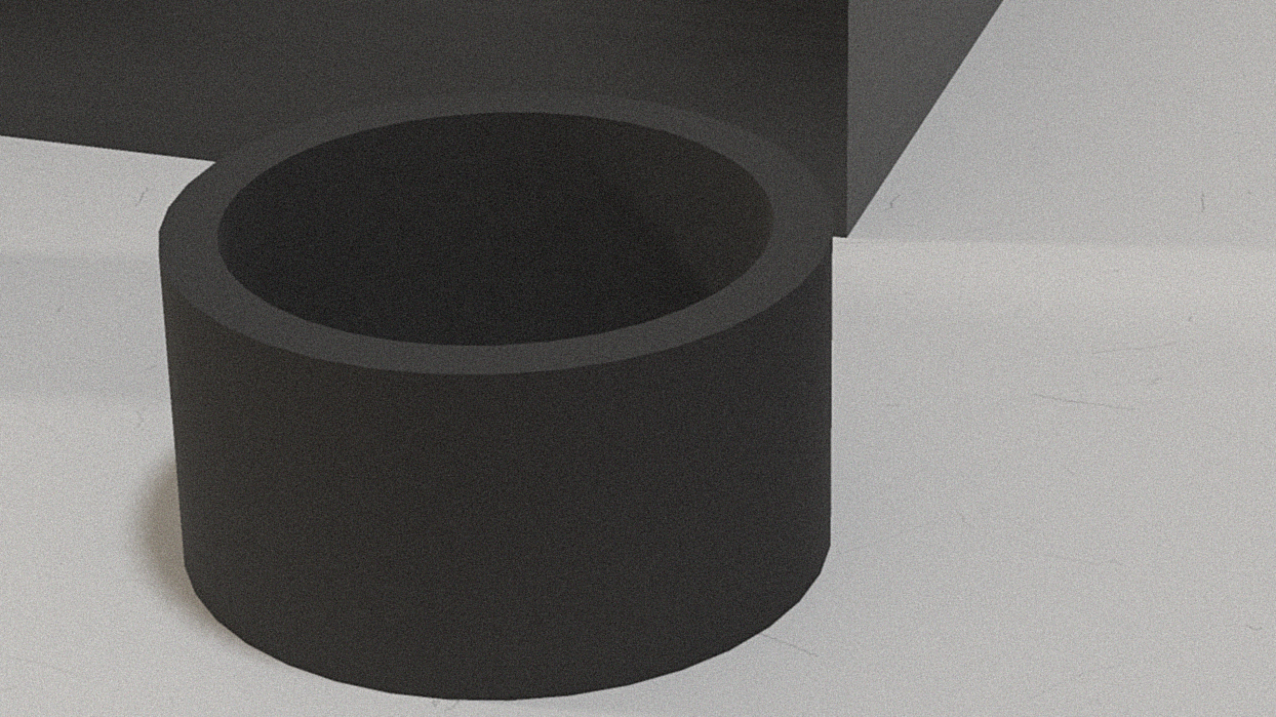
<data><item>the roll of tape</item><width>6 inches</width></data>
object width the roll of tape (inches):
6
